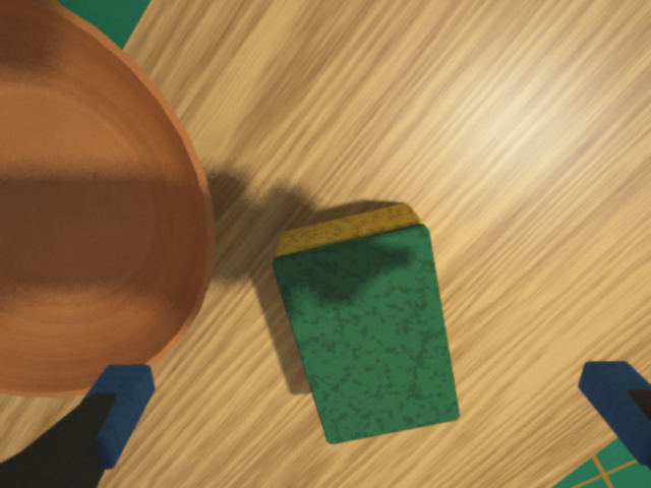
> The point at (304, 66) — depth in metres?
0.178 meters
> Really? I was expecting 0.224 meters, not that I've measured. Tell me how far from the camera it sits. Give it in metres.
0.178 meters
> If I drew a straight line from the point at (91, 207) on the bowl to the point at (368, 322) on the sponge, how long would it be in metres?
0.139 meters
